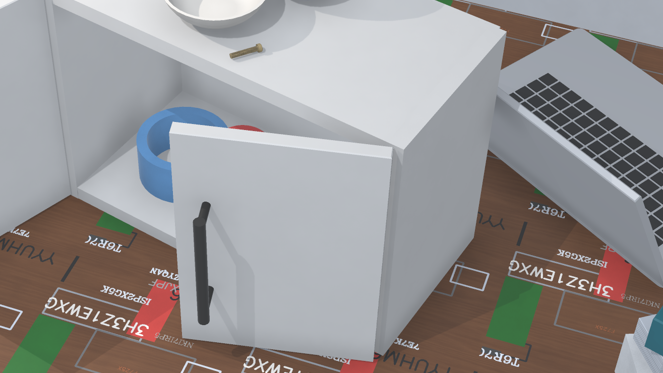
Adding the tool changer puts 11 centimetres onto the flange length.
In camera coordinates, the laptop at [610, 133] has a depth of 156.9 centimetres.
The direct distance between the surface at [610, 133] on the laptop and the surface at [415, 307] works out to 34.6 centimetres.
